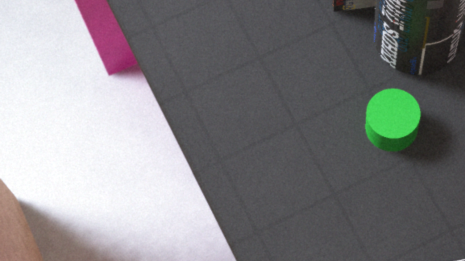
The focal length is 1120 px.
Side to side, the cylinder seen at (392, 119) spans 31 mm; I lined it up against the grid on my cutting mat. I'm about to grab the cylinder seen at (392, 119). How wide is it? 31 mm
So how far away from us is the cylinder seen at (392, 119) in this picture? That's 653 mm.
